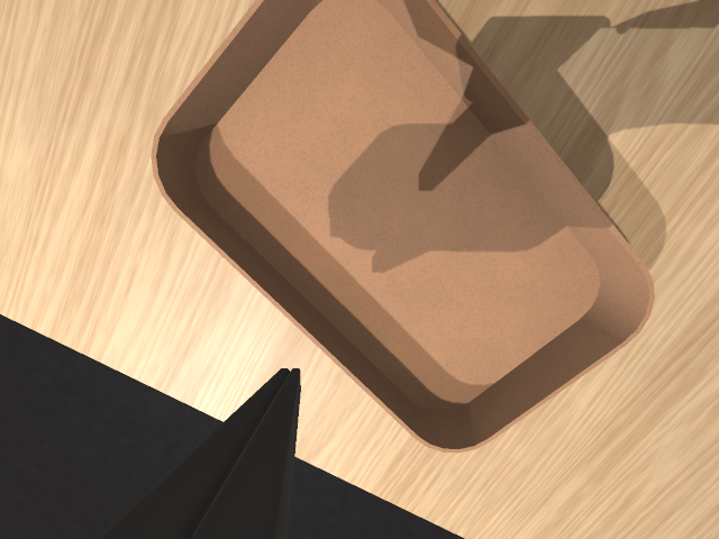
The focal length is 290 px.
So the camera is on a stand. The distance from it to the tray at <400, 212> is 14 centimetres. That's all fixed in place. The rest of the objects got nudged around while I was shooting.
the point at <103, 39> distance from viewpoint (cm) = 13
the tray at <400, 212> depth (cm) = 14
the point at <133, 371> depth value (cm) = 17
